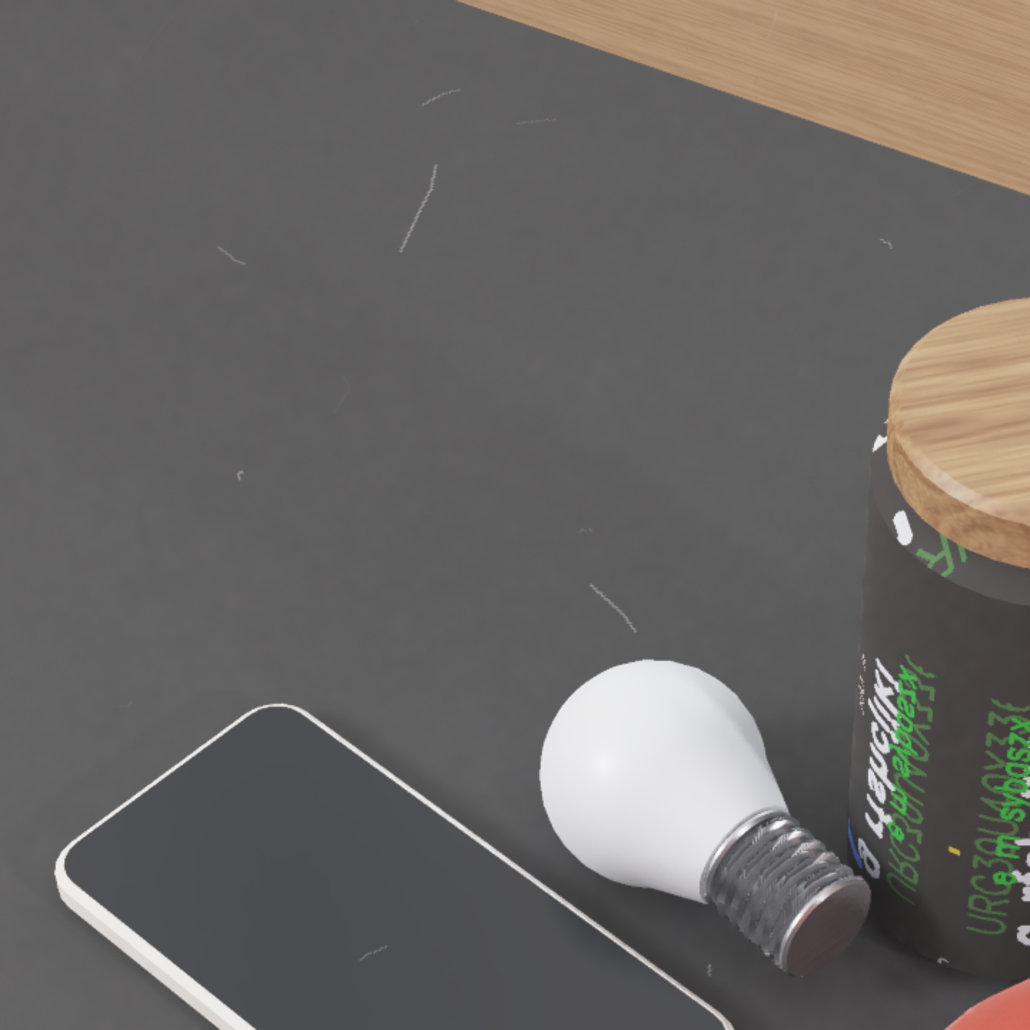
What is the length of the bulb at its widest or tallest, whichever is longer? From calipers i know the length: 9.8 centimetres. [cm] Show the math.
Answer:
Actual size ≈ 9.8 cm (as stated)
There's nothing to calculate: the length is 9.8 cm.
